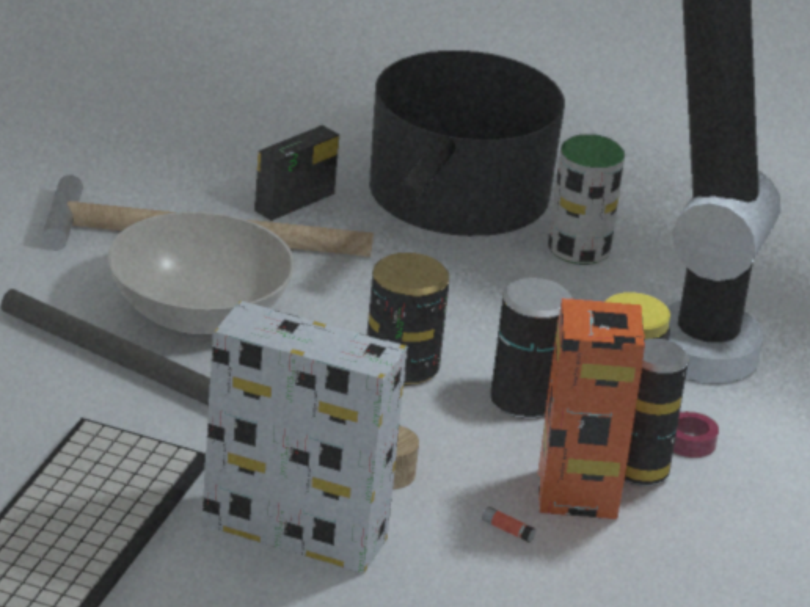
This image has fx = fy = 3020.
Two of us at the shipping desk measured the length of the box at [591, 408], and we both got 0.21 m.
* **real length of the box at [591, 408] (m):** 0.21
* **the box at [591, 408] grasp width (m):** 0.08
